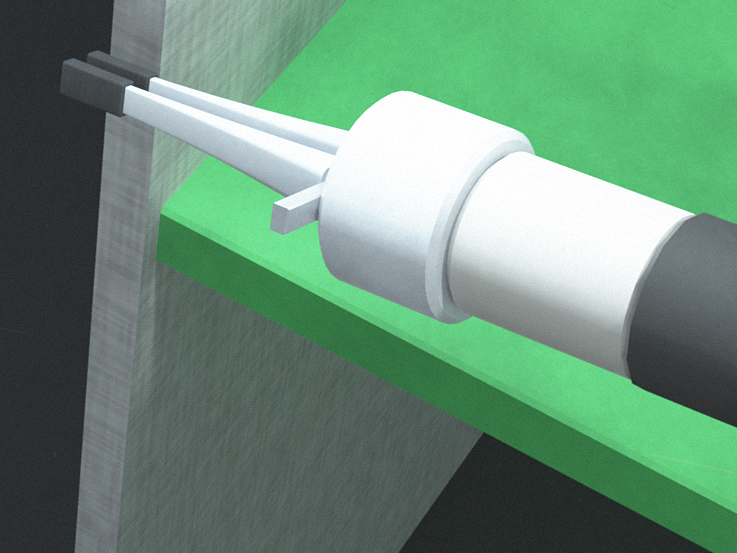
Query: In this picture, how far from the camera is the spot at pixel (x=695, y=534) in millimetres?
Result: 939mm
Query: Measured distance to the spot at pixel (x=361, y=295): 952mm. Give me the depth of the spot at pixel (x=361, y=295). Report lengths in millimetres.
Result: 952mm
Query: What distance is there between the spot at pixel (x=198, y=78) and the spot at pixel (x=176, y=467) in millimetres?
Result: 253mm
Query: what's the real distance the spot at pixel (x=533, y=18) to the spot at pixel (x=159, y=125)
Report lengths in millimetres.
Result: 247mm
